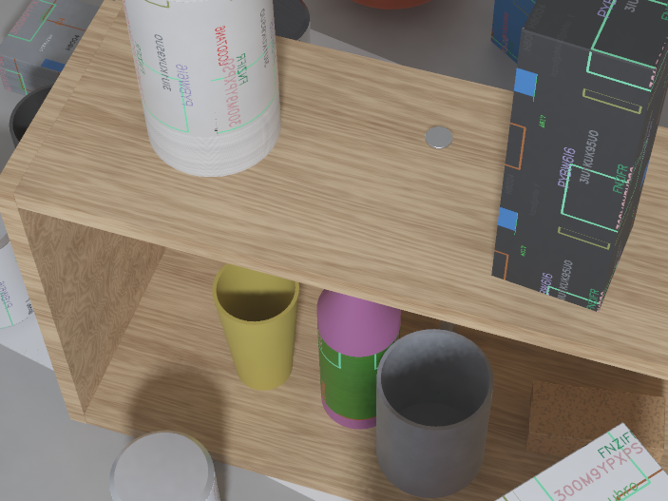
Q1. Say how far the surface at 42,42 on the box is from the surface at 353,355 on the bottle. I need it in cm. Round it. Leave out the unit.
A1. 49

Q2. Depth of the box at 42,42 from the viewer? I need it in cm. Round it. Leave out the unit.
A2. 135

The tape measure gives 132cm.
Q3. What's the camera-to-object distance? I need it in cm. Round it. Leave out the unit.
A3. 132

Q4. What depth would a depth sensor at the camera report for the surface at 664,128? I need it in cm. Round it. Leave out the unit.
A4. 93

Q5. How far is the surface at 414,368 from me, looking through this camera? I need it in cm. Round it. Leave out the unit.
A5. 108

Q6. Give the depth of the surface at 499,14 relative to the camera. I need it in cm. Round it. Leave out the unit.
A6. 134

